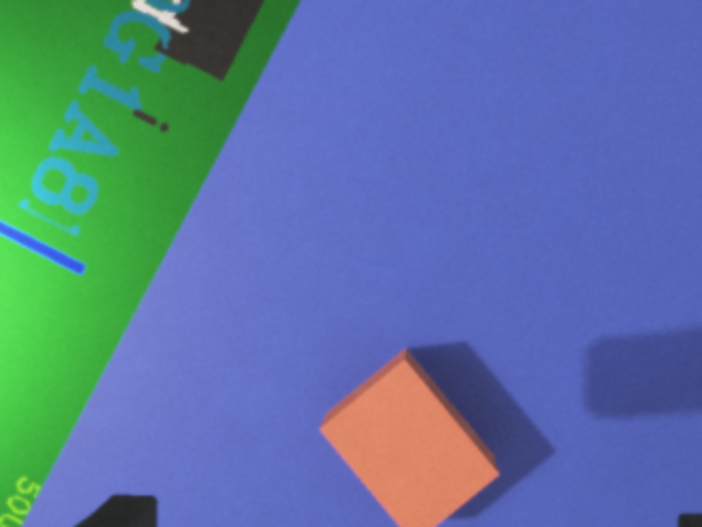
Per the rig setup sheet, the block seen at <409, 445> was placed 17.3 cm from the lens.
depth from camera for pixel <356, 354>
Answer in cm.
18.5 cm.

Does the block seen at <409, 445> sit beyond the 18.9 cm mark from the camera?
No.

